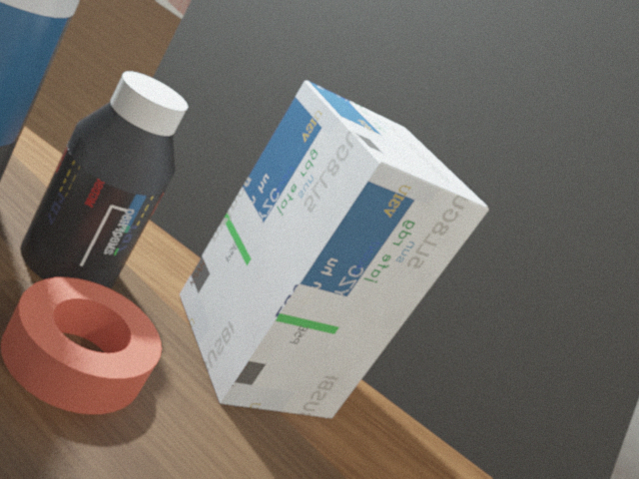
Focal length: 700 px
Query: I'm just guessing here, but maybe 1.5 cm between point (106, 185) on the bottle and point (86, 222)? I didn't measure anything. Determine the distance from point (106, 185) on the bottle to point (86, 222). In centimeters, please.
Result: 2 cm.
